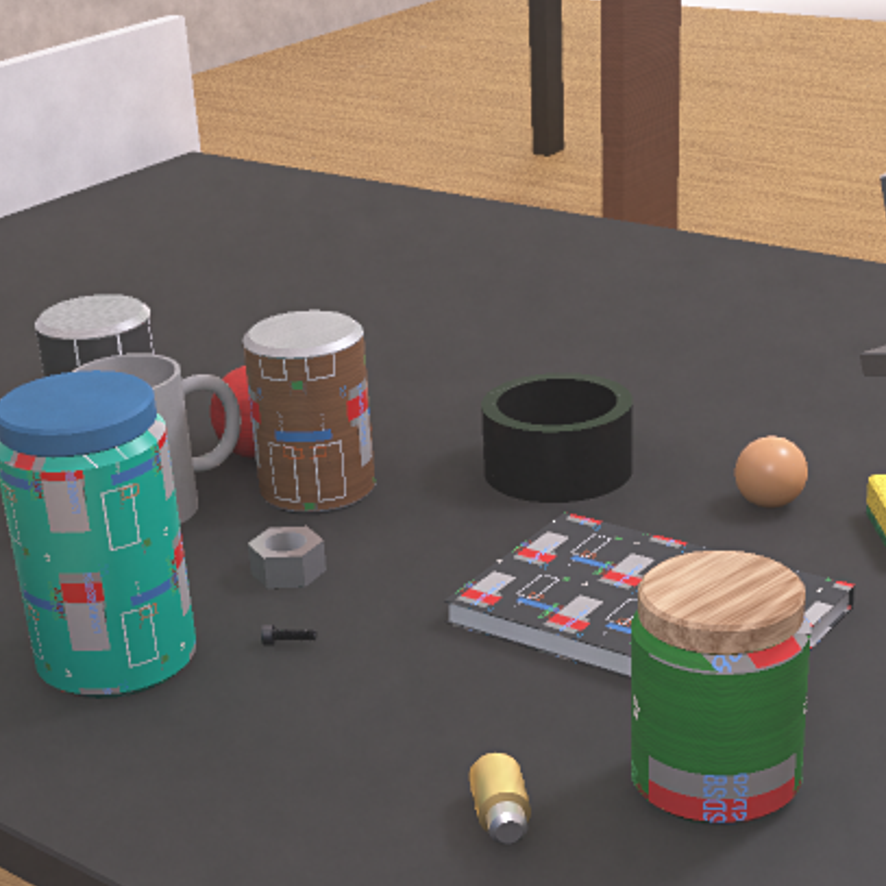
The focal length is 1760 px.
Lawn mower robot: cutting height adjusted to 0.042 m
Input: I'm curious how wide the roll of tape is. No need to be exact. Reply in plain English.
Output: Around 0.09 m, I'd say.
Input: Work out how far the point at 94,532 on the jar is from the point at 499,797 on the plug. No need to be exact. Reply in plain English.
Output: I'd say 0.25 m.
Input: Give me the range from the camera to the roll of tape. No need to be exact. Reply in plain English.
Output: About 1.08 m.
